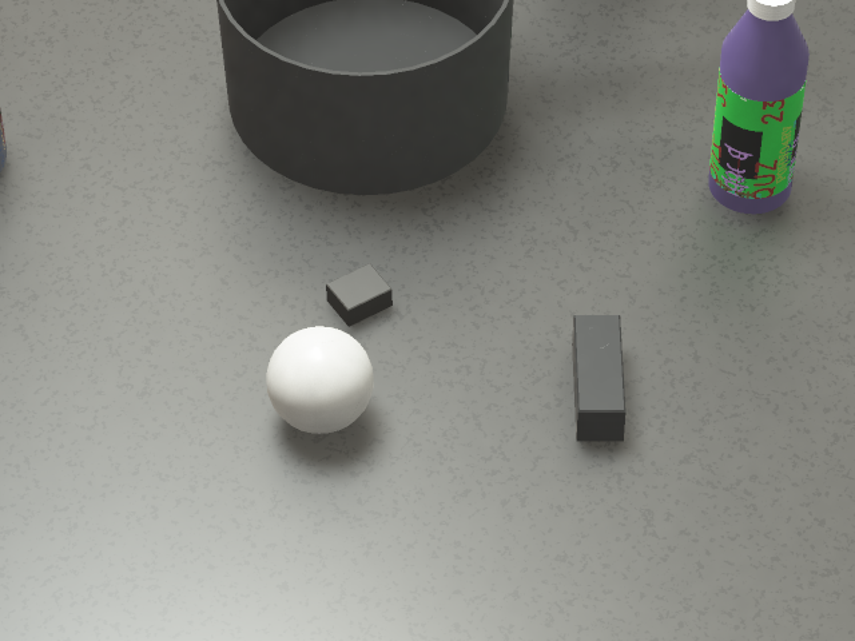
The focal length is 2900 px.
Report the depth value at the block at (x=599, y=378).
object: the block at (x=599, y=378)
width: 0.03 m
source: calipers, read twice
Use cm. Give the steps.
Physical size = 3.0 cm (your figure)
Edge pixels: (573, 379), (622, 376)
Apparent size = √((622 - 573)² + (379 - 376)²) = 49 px
Depth = focal length × physical size / apparent size = 2900 × 3.0 / 49 = 177.6 cm
